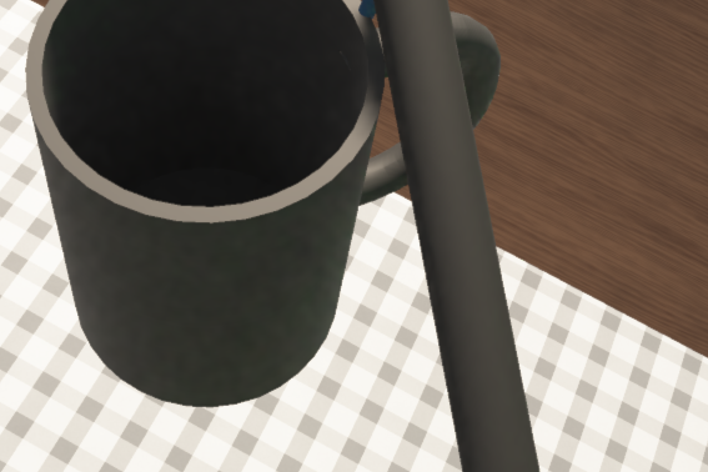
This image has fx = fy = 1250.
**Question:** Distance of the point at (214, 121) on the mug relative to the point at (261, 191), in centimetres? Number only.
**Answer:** 2.6

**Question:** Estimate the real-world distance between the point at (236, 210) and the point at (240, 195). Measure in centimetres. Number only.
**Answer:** 10.4

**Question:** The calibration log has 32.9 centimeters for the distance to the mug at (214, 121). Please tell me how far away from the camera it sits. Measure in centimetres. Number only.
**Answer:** 32.9

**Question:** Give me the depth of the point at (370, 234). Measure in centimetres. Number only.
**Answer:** 51.8

